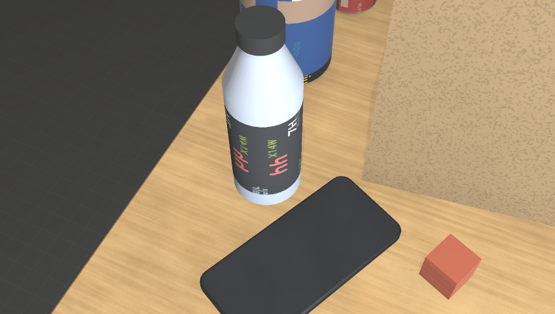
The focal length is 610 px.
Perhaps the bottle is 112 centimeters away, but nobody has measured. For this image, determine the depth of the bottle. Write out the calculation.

True size ≈ 5.1 cm
Opposite edges: (224, 104), (302, 104)
Apparent size = 302 - 224 = 78 px
Distance = focal length · true size / apparent size = 610 · 5.1 / 78 = 39.9 cm
